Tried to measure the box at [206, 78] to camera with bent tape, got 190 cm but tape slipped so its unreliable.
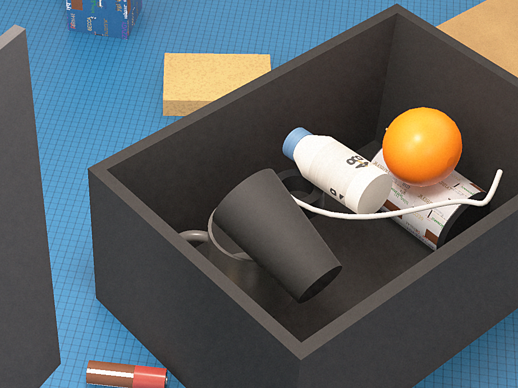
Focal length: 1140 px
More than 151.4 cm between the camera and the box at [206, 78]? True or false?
false
